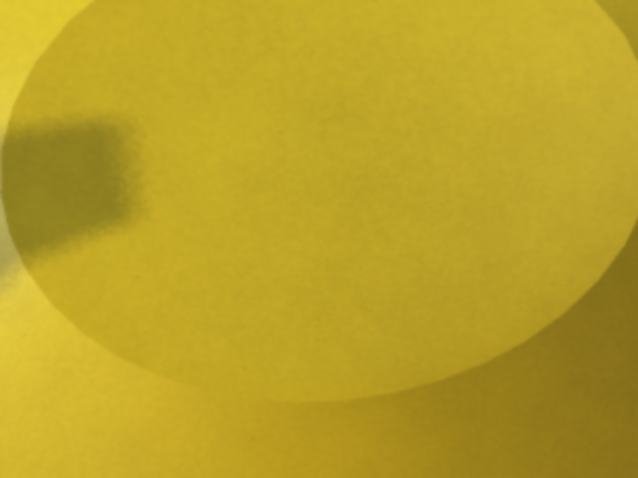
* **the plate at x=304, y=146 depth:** 14.5 cm
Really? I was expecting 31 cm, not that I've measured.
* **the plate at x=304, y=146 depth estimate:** 14.5 cm
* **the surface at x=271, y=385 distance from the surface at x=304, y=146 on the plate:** 4.4 cm
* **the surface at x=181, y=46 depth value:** 13.3 cm
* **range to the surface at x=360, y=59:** 13.6 cm
